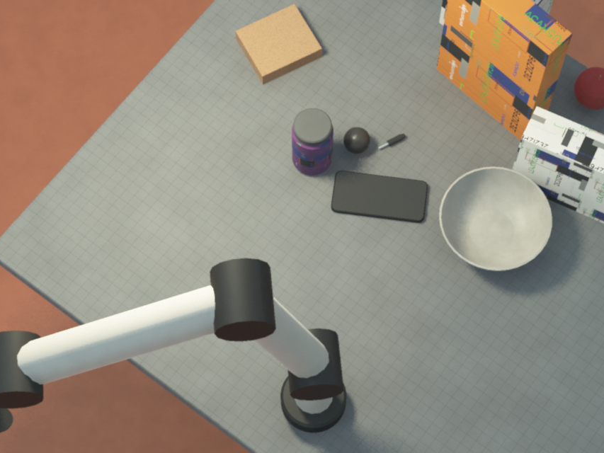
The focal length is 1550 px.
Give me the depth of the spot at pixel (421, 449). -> 2.29 meters
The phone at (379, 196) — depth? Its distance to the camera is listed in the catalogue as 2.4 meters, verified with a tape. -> 2.4 meters
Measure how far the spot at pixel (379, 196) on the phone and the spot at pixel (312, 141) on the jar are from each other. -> 0.16 meters
